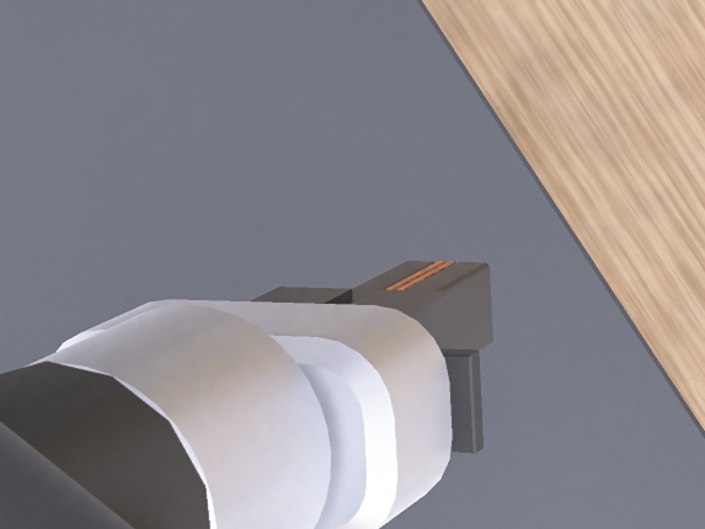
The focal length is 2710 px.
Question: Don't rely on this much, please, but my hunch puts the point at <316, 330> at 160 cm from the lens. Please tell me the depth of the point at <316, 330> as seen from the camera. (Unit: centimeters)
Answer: 59

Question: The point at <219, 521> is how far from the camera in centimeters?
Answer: 52.9

